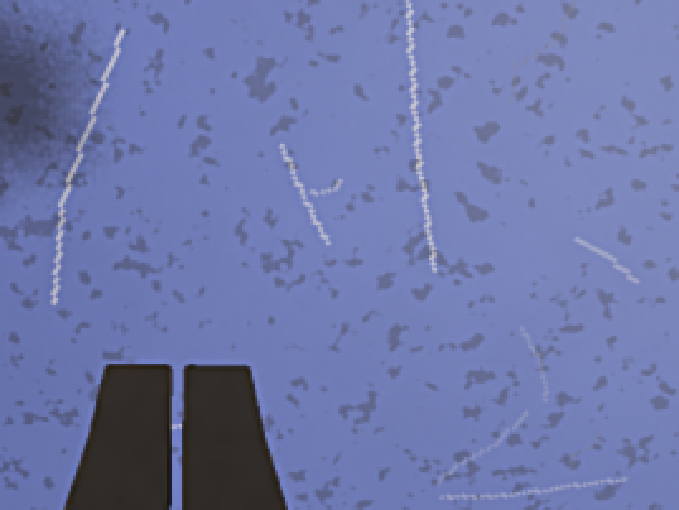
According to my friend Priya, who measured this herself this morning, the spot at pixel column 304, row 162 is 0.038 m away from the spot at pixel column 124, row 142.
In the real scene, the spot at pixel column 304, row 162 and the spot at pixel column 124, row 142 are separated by 0.038 m, point to point.
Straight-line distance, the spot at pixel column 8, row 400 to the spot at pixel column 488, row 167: 0.121 m.
